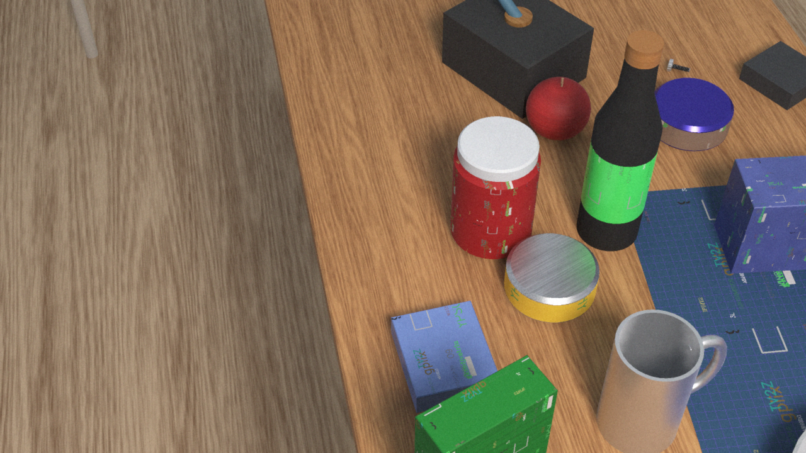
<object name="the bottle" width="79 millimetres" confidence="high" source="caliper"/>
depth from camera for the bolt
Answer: 1636 millimetres
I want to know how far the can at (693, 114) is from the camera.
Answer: 1512 millimetres
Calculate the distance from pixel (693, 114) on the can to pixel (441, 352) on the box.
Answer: 537 millimetres
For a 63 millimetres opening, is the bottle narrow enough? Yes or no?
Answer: no
